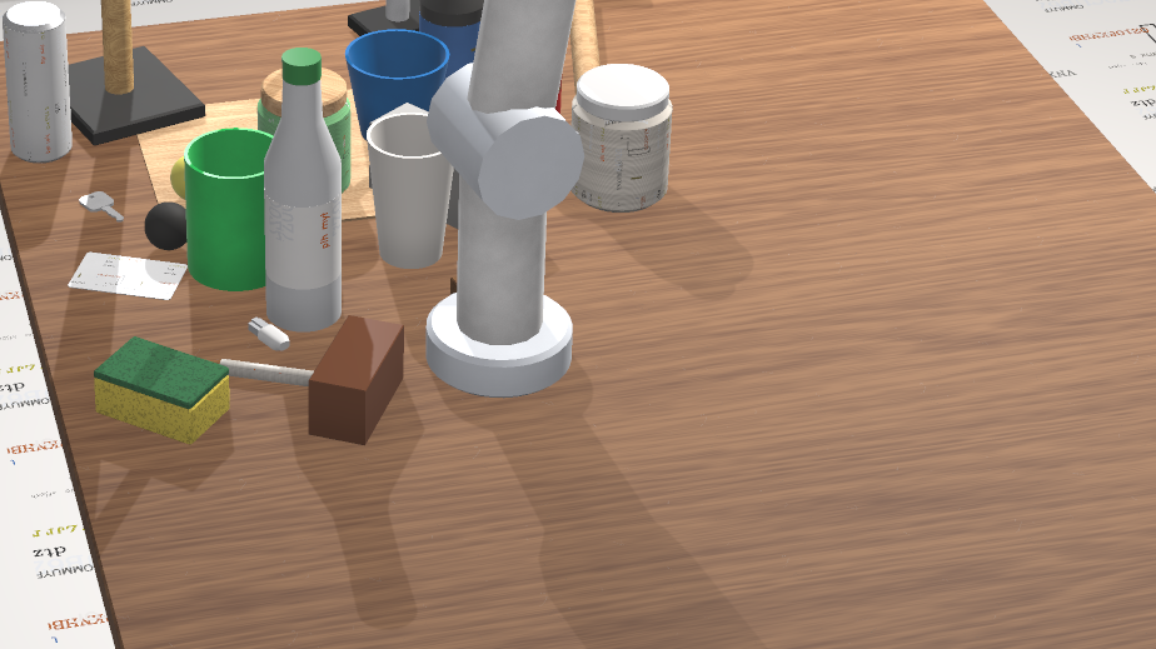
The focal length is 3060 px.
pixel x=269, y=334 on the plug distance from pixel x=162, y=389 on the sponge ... 0.14 m
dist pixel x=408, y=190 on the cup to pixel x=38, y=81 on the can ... 0.36 m
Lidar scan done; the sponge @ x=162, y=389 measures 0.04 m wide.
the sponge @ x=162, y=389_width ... 0.04 m
